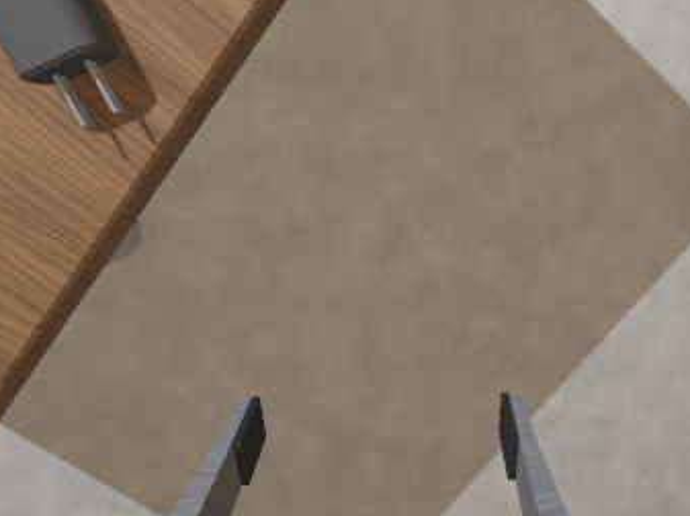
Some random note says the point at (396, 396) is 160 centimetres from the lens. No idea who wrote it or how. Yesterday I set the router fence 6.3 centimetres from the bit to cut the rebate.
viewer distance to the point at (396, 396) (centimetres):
101.2
